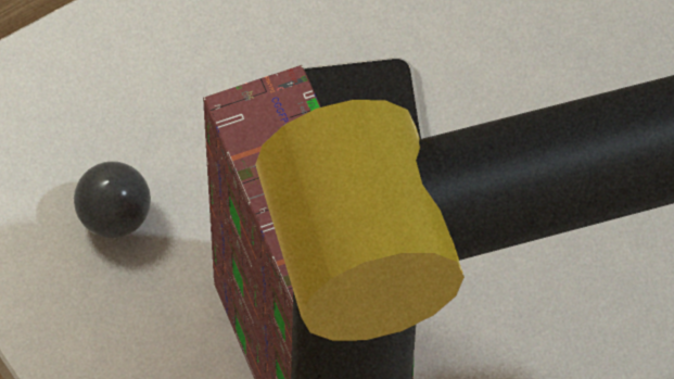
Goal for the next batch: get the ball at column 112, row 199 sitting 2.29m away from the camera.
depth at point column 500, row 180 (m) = 2.16
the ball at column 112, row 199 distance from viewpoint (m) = 2.65
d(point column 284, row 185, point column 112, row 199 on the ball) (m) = 0.51
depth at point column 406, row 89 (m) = 2.73
